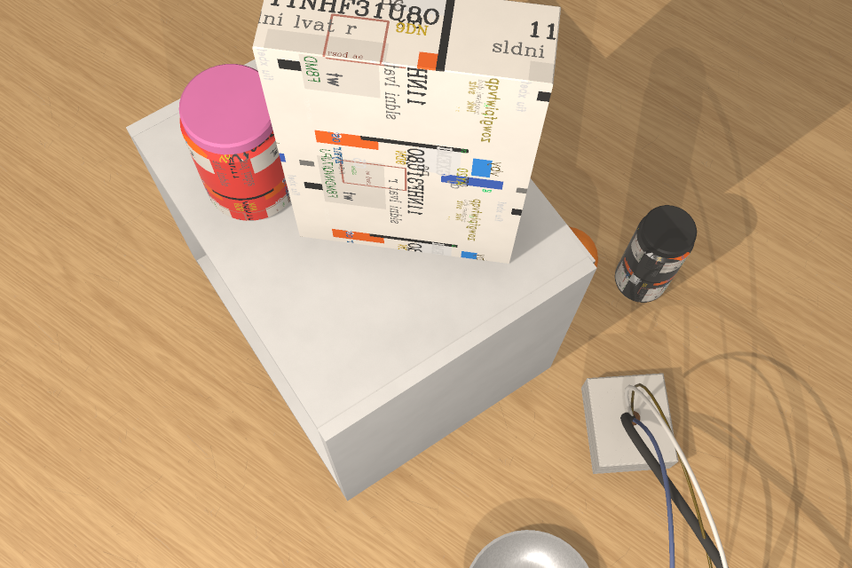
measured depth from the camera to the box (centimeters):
65.8
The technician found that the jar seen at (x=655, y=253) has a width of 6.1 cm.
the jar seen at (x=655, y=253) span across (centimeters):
6.1
